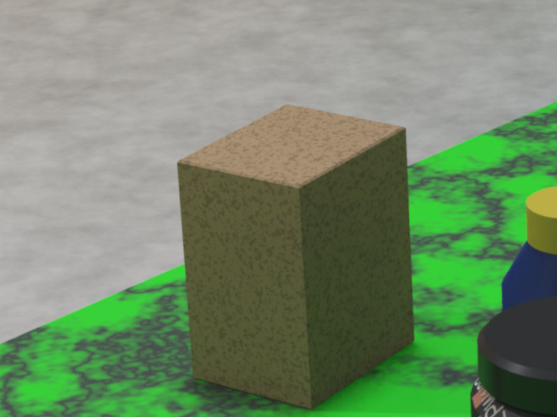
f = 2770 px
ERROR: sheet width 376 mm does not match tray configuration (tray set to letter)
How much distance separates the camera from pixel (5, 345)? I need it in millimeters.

1078

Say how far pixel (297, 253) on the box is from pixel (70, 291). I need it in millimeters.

1762

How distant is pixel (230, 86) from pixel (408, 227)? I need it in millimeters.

2243

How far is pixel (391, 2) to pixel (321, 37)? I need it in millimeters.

156

